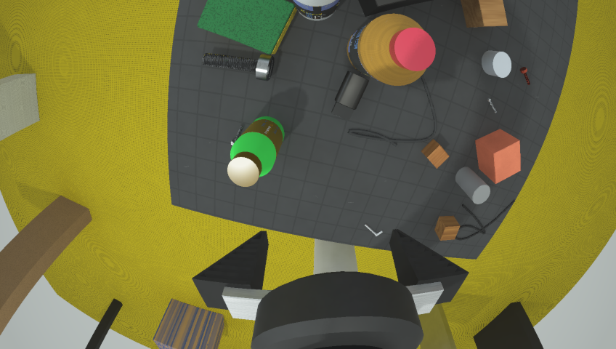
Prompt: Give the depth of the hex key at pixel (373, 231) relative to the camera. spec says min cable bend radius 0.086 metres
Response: about 0.379 metres

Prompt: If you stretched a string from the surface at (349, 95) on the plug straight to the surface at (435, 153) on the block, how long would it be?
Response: about 0.135 metres

